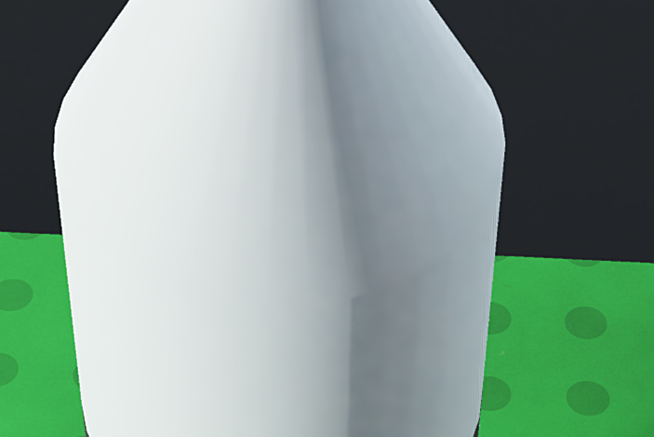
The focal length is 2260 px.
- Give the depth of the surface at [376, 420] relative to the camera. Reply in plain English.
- Estimated at 44.5 centimeters.
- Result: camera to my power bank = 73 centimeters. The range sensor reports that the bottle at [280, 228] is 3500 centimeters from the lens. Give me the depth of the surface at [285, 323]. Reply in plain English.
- 41.6 centimeters from the camera.
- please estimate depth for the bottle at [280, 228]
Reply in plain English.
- 3500 centimeters can't be right. It looks like about 40.8 centimeters.
